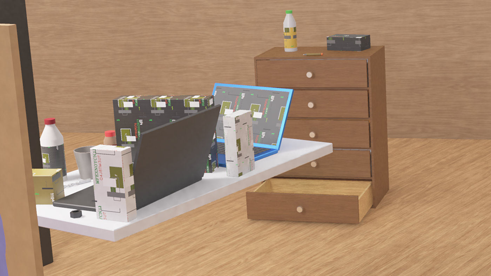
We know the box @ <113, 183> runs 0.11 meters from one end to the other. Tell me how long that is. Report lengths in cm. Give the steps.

True size = 11.0 cm (as stated)
There's nothing to calculate: the length is 11.0 cm.
